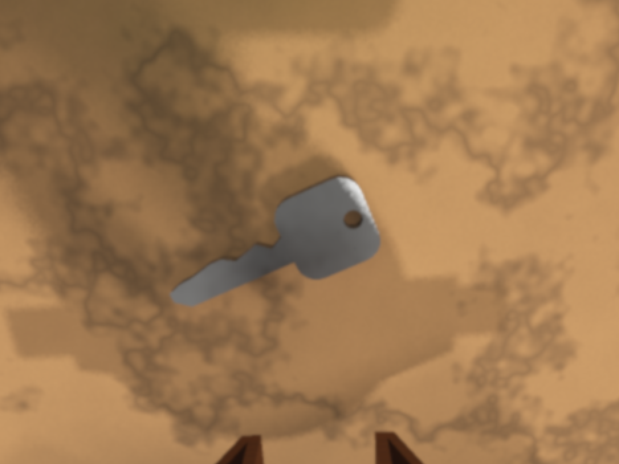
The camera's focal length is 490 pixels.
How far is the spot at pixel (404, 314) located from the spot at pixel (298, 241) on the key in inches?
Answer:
Close to 1.2 inches.
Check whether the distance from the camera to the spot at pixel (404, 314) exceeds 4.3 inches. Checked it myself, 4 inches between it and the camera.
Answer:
No
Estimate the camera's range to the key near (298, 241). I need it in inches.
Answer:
That's 3.7 inches.
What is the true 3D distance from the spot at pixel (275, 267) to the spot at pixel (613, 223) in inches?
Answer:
I get 2.7 inches.
